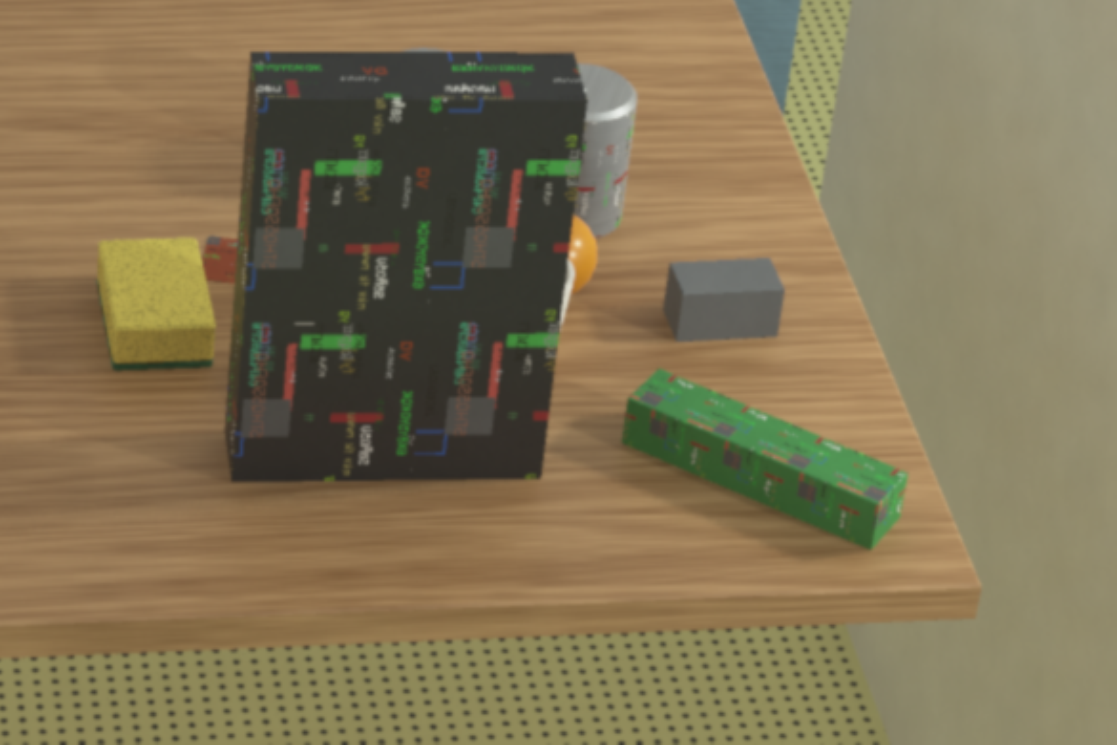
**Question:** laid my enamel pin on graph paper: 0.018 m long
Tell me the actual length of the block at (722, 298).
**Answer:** About 0.08 m.

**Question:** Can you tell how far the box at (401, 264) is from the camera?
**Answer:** The box at (401, 264) sits about 2.59 m away.

